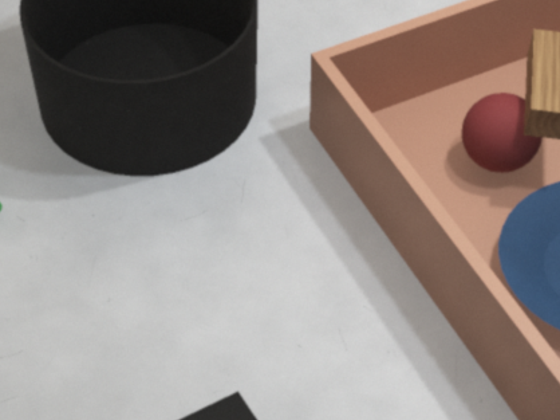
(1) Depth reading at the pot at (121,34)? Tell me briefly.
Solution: 111.8 centimetres or so.
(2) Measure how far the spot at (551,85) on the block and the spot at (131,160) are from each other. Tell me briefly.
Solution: 29.7 centimetres or so.
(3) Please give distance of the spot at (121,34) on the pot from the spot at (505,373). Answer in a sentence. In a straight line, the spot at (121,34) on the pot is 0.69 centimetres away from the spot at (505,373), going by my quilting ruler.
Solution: About 43 centimetres, going by the photo. Is 0.69 centimetres a typo?
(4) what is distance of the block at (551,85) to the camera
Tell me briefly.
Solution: Around 96.7 centimetres.
